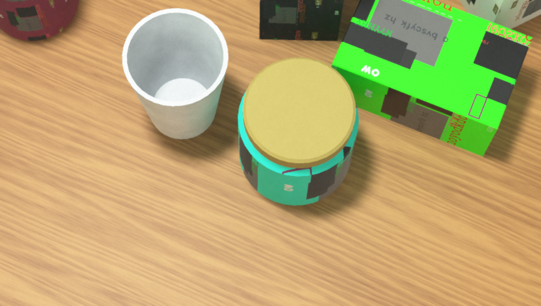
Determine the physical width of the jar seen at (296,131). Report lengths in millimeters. 81 mm
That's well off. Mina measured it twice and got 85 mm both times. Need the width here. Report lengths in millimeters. 85 mm
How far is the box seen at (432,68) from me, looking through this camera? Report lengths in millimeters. 953 mm
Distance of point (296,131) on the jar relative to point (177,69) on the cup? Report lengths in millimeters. 146 mm
